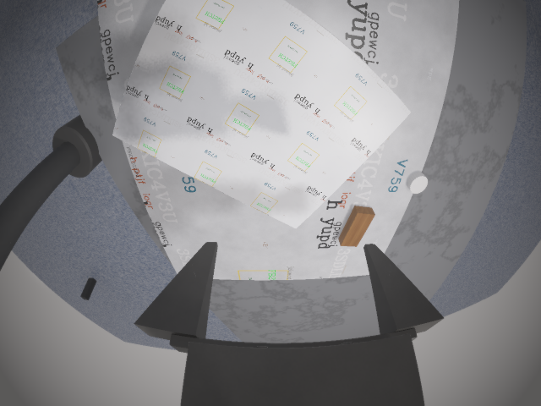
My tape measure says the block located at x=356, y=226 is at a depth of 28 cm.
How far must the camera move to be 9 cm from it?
19 cm
